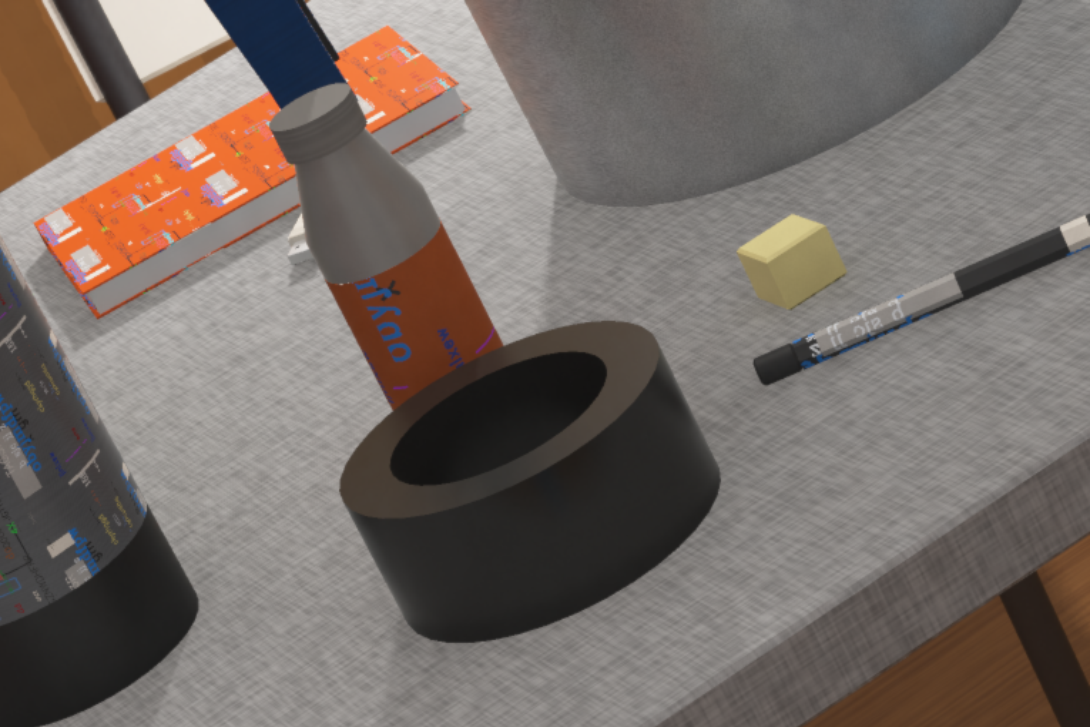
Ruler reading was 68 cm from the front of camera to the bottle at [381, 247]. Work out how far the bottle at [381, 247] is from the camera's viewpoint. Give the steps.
Distance = 68.0 cm (given)
There's nothing to calculate: the depth is 68.0 cm.
